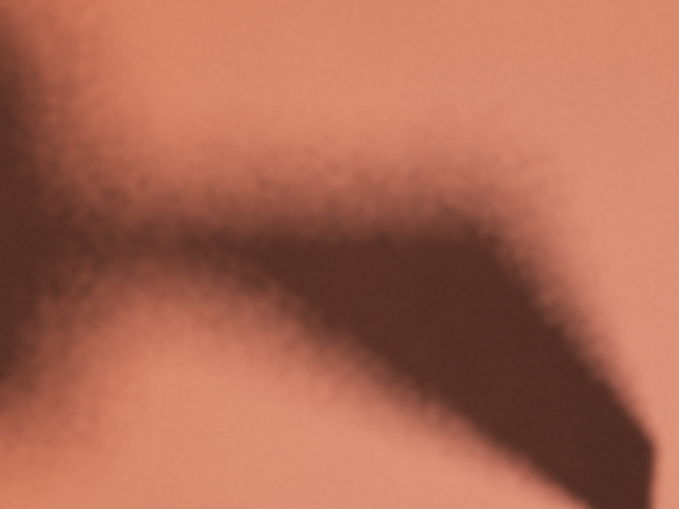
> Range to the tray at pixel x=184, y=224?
129 mm
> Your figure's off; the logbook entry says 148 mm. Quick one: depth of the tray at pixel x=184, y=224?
148 mm
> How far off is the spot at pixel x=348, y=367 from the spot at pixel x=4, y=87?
56 mm
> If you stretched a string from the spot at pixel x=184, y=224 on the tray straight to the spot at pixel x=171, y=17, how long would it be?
25 mm
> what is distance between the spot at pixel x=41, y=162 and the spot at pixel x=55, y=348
23 mm
